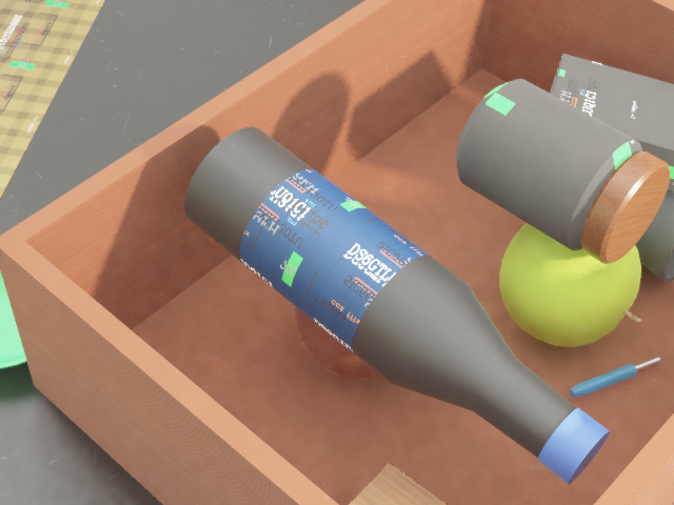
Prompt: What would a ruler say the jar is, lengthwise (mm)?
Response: Around 107 mm, longest side.

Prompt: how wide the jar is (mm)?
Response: Approximately 62 mm.

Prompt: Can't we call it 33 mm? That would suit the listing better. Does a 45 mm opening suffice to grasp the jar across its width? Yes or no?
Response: no

